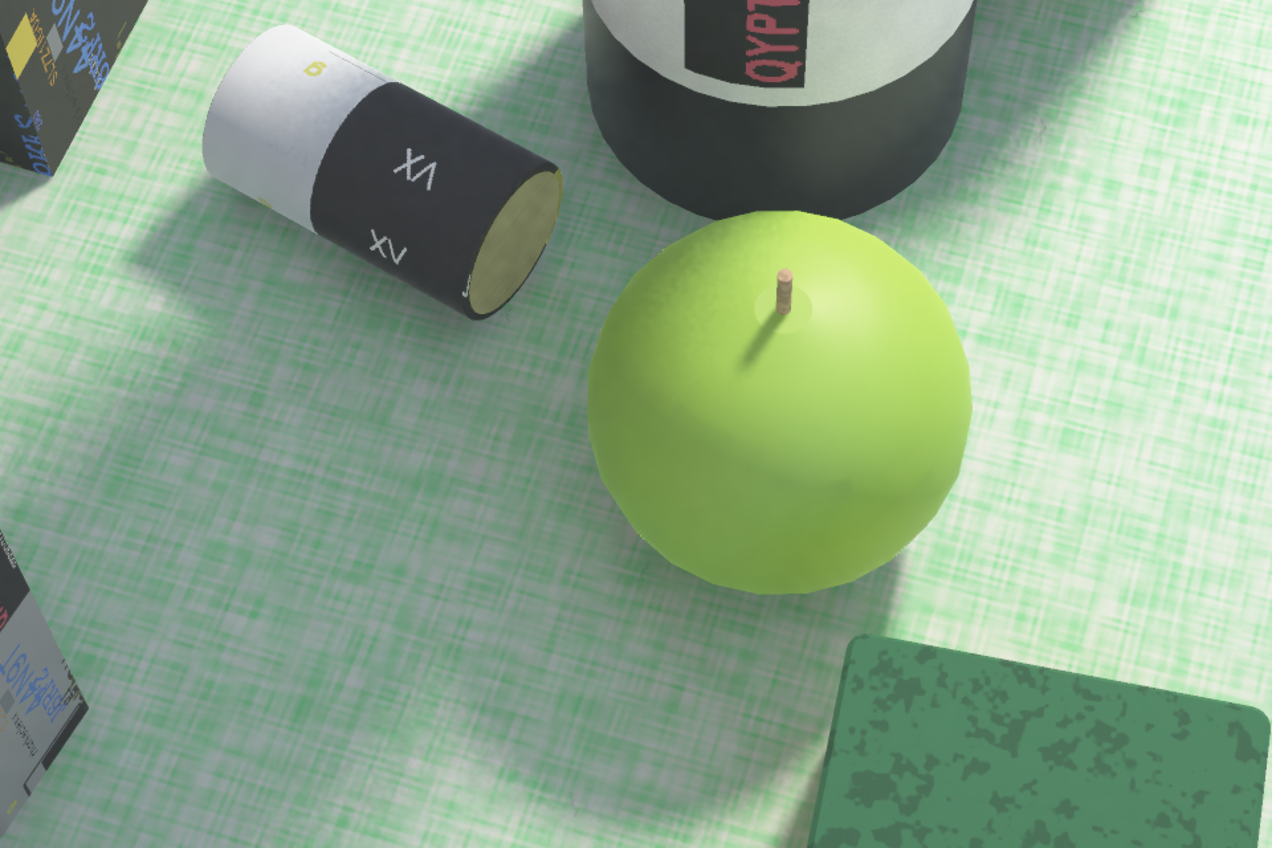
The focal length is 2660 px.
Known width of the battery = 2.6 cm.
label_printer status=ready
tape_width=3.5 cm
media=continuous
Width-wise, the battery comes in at 2.6 cm.
